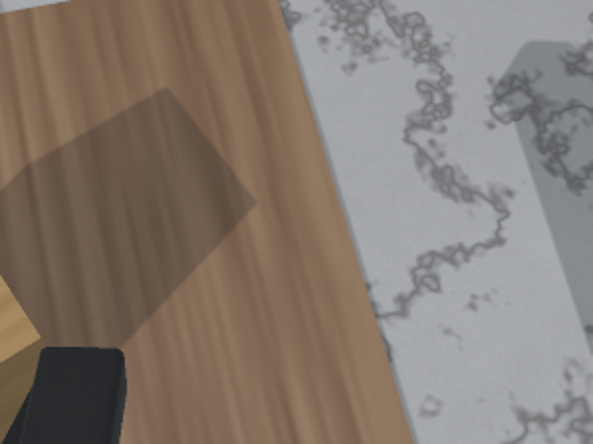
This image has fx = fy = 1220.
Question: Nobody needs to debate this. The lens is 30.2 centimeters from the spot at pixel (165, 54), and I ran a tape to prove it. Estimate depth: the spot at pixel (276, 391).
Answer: approximately 26.4 centimeters

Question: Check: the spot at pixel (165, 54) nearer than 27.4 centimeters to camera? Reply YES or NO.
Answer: NO

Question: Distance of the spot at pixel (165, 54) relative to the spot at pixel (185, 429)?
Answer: approximately 9.6 centimeters

